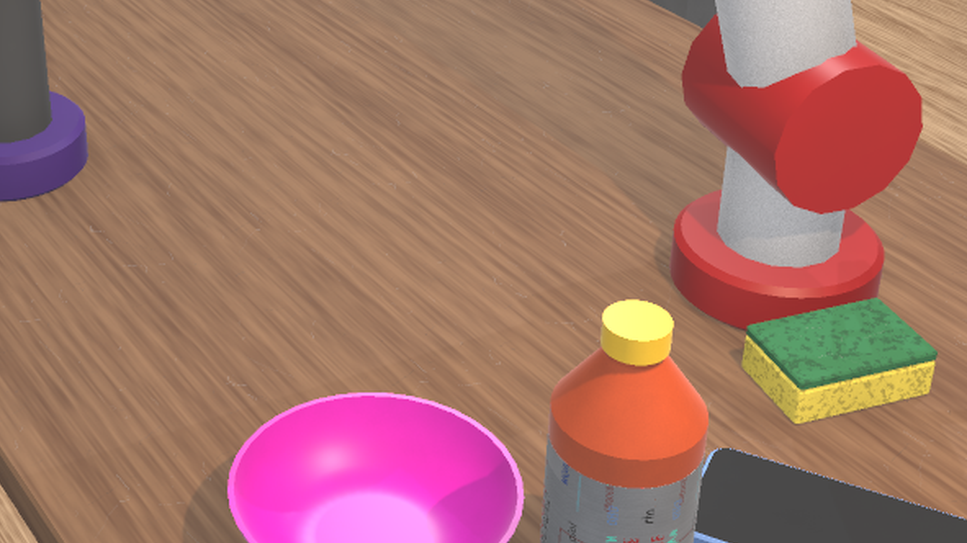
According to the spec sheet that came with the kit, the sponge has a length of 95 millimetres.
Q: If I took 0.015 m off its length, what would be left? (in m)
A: 0.08 m
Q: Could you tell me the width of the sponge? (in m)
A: 0.062 m
